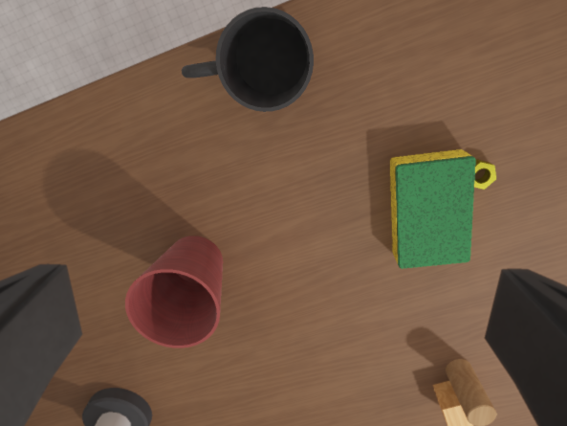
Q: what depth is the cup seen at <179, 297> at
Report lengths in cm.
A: 45.1
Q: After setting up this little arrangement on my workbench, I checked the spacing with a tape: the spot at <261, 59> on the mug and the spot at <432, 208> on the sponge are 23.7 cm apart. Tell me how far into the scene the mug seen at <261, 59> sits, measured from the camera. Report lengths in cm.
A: 40.9
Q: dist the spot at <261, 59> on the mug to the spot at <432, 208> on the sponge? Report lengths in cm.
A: 23.7
